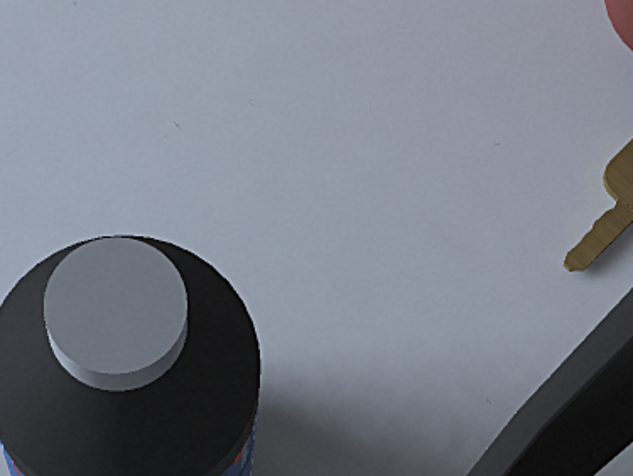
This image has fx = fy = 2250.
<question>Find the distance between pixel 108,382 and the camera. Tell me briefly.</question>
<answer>18.5 inches, roughly.</answer>
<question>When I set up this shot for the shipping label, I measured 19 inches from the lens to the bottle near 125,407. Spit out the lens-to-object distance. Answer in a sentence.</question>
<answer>It's 19 inches away.</answer>
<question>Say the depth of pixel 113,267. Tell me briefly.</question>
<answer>18.5 inches from the camera.</answer>
